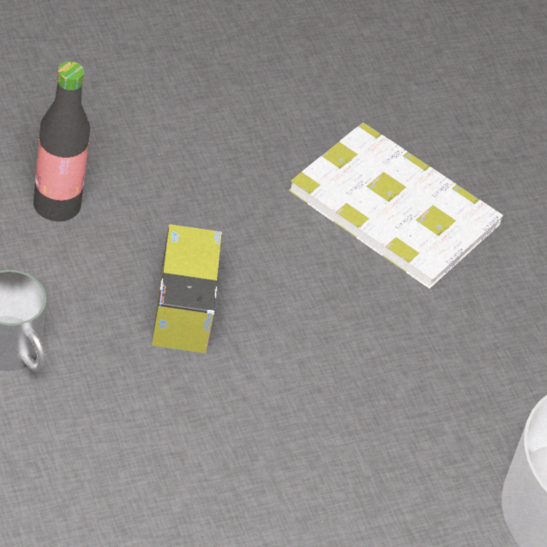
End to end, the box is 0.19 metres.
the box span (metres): 0.19
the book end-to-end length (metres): 0.3
